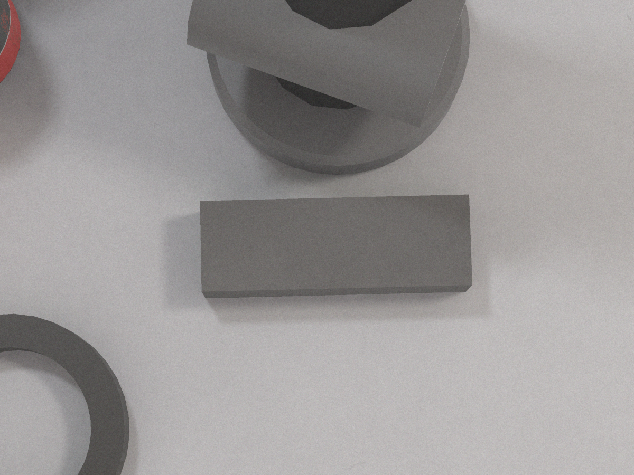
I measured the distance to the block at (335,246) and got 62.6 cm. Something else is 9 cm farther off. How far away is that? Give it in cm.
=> 71.6
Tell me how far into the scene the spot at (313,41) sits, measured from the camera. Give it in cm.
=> 54
